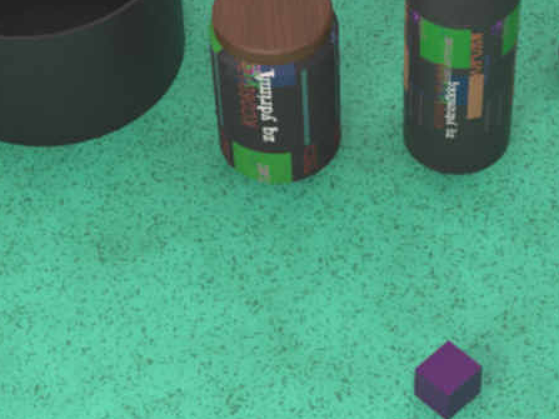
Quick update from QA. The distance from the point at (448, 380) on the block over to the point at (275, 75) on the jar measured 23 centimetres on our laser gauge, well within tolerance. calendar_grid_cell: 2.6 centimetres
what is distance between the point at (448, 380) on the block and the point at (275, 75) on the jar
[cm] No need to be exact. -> 23
